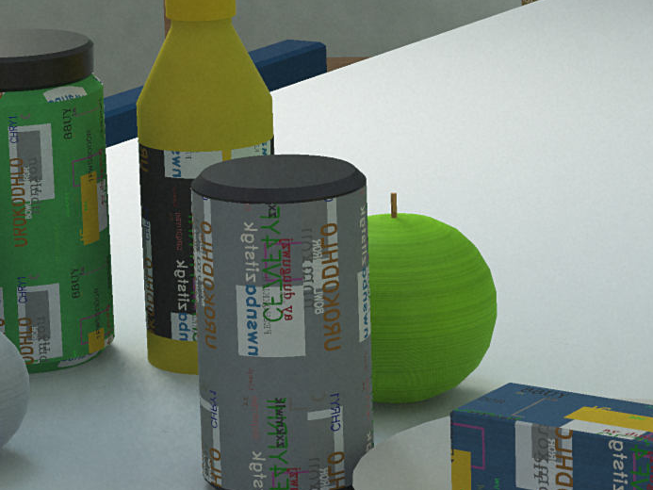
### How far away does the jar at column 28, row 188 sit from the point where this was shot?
About 1.339 meters.

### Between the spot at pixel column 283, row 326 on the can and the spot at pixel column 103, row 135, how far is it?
About 0.232 meters.

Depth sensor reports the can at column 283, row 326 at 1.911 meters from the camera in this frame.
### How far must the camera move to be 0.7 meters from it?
1.211 meters.

